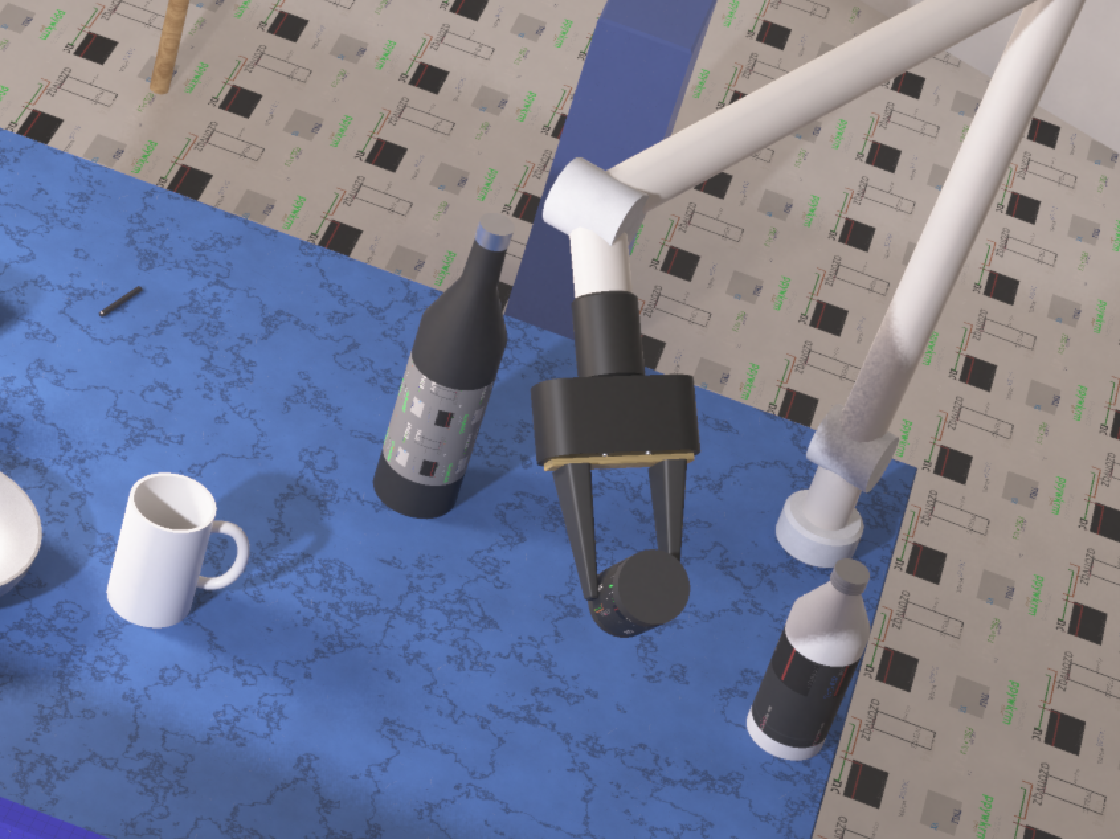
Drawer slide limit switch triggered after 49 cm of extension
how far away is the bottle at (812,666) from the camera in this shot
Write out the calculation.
Actual span ≈ 6.7 cm
Edges: (777, 641), (853, 674)
Span in the image = √((853 − 777)² + (674 − 641)²) = 83 px
Focal length ≈ 3560 px
Distance = focal length × actual span ÷ span in the image = 3560 × 6.7 ÷ 83 = 287.4 cm
